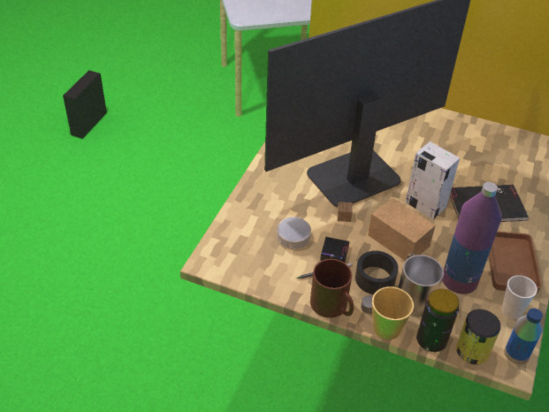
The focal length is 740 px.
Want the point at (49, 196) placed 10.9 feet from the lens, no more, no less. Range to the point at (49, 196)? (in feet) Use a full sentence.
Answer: In camera coordinates, the point at (49, 196) has a depth of 9.4 feet.
